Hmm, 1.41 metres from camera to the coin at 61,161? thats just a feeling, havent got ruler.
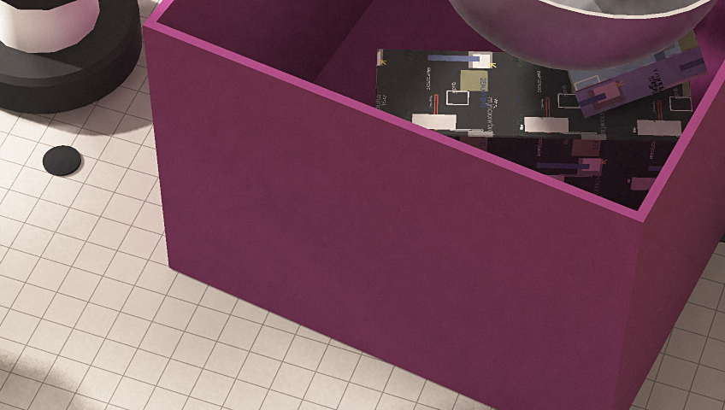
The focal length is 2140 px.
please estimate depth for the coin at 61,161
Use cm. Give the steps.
Real size ≈ 2.5 cm
Edge pixels: (43, 160), (80, 160)
Size in pixels = 80 - 43 = 37 px
Depth = focal length · real size / size in pixels = 2140 · 2.5 / 37 = 144.6 cm
